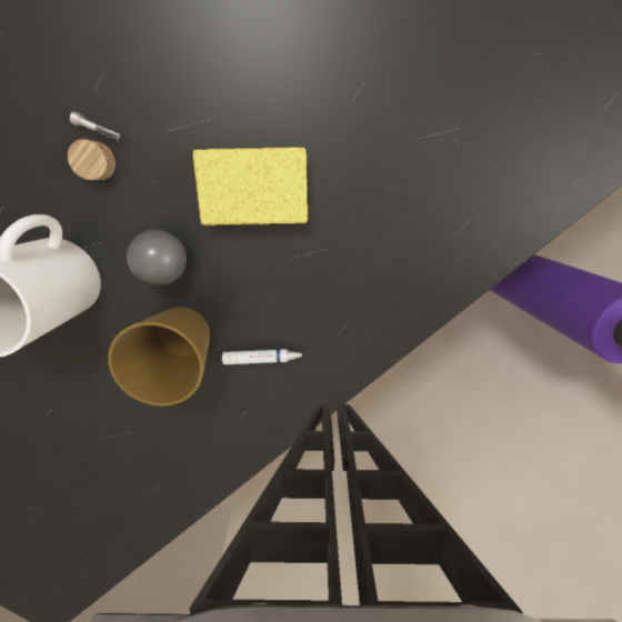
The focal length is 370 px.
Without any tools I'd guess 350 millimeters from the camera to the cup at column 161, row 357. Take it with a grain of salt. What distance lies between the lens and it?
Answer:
428 millimeters
